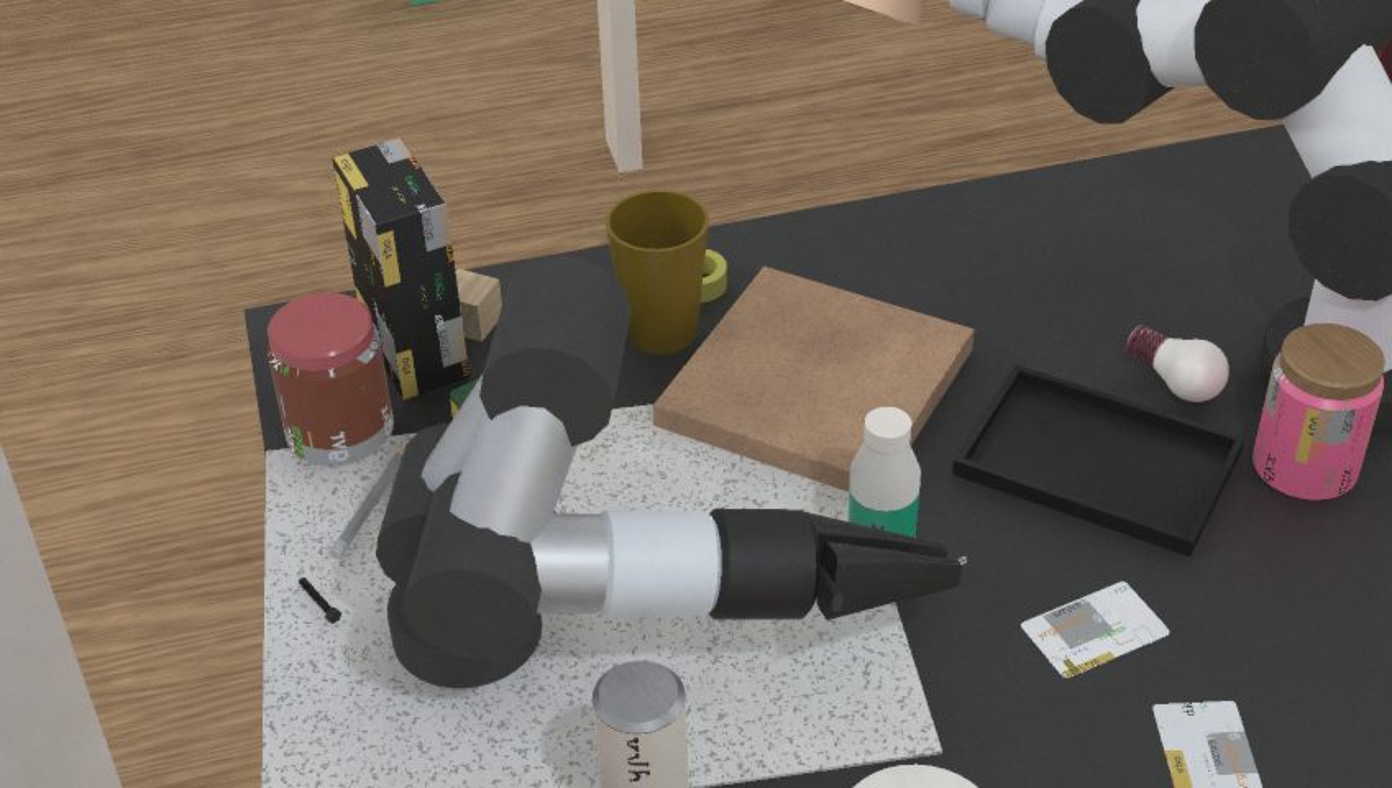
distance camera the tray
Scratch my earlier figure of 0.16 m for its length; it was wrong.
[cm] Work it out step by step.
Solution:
Actual span ≈ 18.1 cm
Edge pixels: (982, 418), (1218, 497)
Span in the image = √((1218 - 982)² + (497 - 418)²) = 249 px
Focal length ≈ 1940 px
Depth = focal length × actual span / span in the image = 1940 × 18.1 / 249 = 141.0 cm
